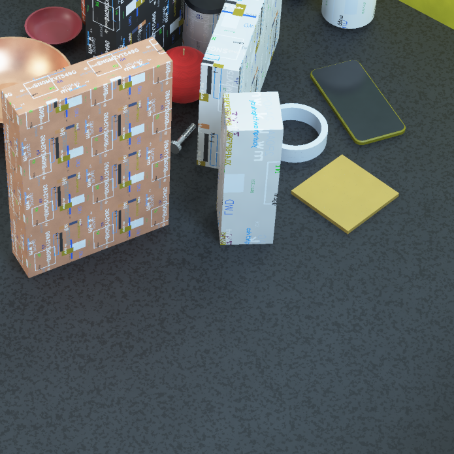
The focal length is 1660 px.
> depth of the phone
2.34 m
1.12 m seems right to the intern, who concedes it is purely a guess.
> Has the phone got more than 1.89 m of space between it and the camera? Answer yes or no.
Yes
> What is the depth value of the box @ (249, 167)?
2.07 m
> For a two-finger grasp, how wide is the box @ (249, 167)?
0.07 m
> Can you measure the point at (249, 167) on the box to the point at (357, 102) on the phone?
0.34 m
